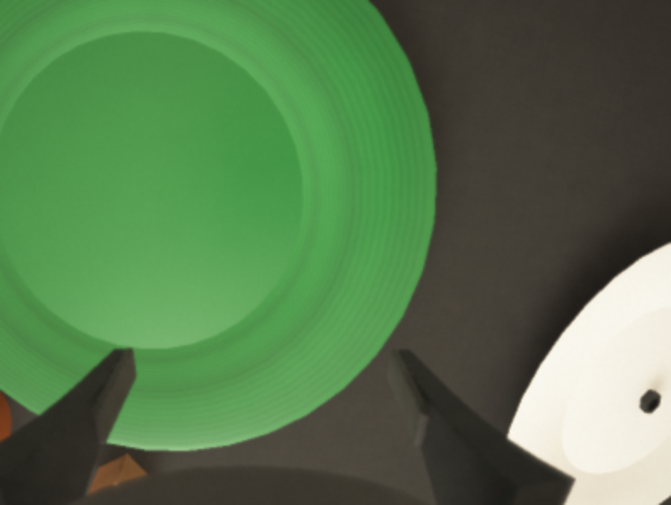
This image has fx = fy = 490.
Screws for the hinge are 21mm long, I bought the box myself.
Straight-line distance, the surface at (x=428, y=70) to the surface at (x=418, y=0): 29mm.
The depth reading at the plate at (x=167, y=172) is 180mm.
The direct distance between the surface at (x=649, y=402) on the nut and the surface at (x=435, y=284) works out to 164mm.
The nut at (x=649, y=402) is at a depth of 240mm.
